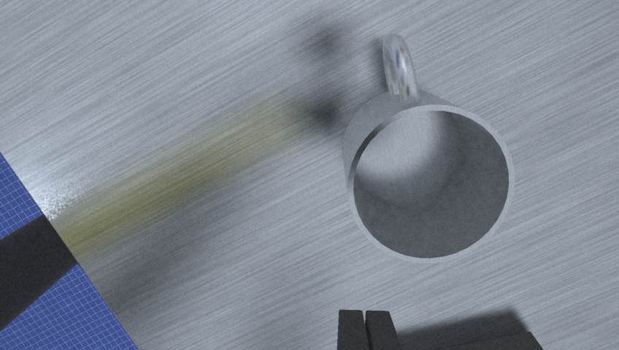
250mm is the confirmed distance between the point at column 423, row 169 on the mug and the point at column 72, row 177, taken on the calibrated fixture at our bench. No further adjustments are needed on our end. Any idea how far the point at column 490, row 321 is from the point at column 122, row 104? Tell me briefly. It comes to 312mm.
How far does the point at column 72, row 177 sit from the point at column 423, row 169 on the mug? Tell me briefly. 250mm
